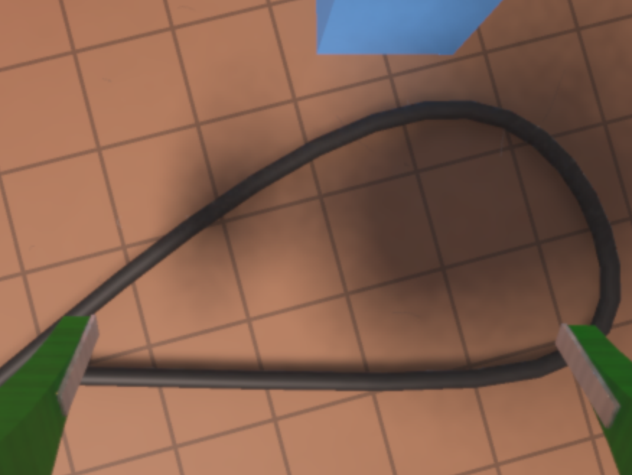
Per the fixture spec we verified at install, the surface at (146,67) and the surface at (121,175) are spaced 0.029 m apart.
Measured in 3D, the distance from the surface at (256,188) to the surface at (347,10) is 0.046 m.
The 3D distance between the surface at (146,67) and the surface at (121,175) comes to 0.029 m.
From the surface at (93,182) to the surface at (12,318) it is 0.04 m.
